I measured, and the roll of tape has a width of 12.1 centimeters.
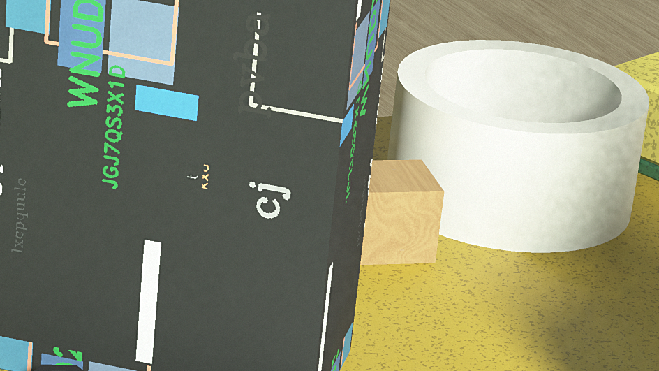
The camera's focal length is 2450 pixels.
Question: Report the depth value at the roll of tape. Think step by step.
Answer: True size = 12.1 cm (your figure)
Edges: (391, 129), (638, 162)
Size in pixels = √((638 - 391)² + (162 - 129)²) = 249 px
Depth = focal length · true size / size in pixels = 2450 · 12.1 / 249 = 119.1 cm
